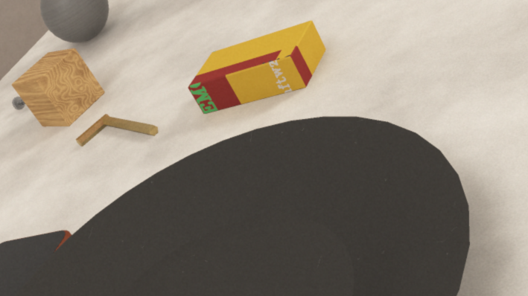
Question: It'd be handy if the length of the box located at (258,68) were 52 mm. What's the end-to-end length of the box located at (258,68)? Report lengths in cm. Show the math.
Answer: Depth ≈ 46.6 cm
Endpoints: (190, 92), (325, 48)
Size in pixels = sqrt((325 - 190)^2 + (92 - 48)^2) = 142 px
Focal length ≈ 770 px
Real size = depth * size in pixels / focal length = 46.6 * 142 / 770 = 8.6 cm
